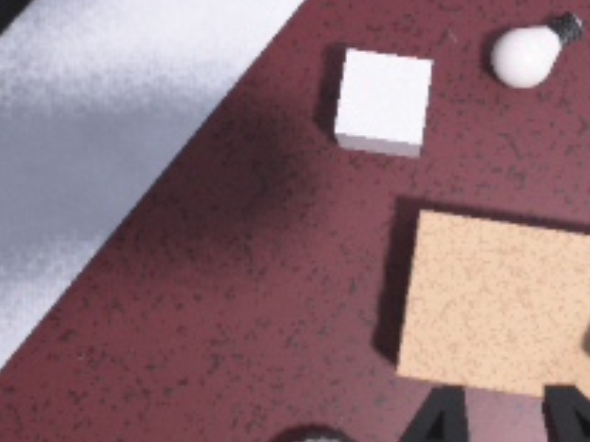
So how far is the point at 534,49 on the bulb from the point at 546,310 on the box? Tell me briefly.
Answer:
116 mm
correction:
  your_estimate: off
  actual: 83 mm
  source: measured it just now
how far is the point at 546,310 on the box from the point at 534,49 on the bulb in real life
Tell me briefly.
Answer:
Straight line: 83 mm.
